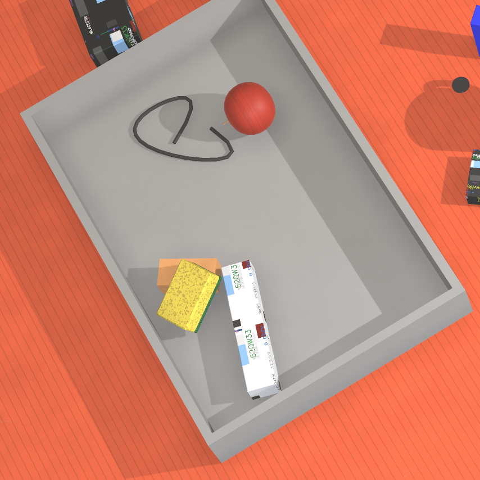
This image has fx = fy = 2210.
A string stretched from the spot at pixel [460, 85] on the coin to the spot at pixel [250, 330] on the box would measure 0.5 m.
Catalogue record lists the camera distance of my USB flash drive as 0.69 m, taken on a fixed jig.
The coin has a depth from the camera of 3.2 m.
